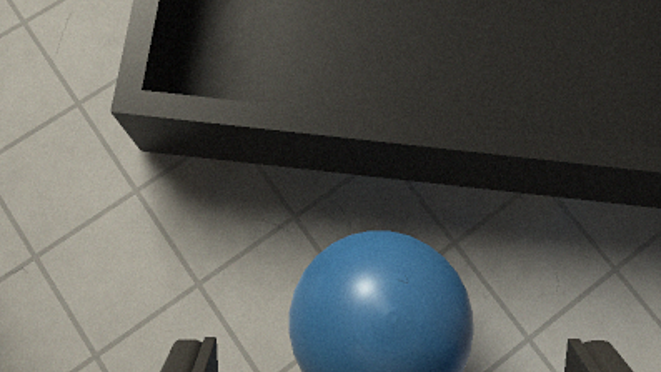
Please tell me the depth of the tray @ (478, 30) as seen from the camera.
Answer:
roughly 198 mm
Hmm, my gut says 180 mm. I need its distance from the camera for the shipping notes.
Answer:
roughly 198 mm
